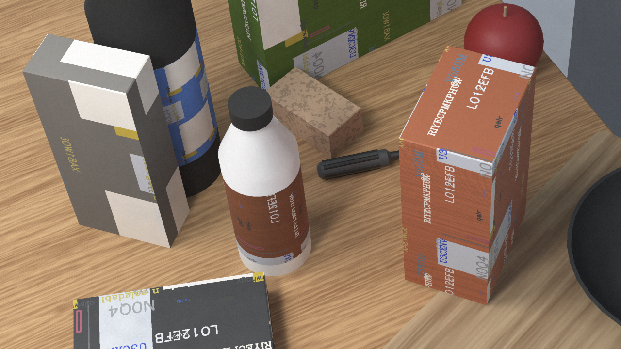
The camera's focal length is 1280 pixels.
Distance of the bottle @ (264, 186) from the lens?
Approximately 89.5 centimeters.

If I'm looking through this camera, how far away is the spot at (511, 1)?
Roughly 235.5 centimeters from the viewpoint.

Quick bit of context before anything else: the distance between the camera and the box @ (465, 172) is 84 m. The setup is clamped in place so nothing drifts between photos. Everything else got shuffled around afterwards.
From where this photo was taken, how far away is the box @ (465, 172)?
About 83.6 centimeters, going by the photo. Is 84 m a typo?

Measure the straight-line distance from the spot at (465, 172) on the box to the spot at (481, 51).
Looks like 24.1 centimeters.

